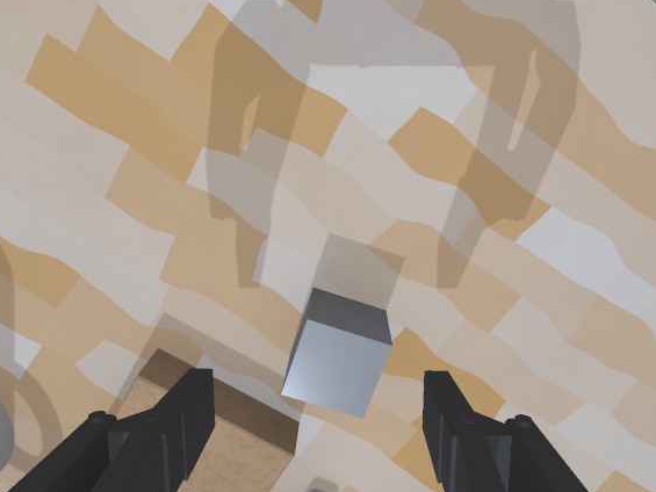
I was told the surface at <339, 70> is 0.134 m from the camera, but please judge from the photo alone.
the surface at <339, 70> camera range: 0.194 m.
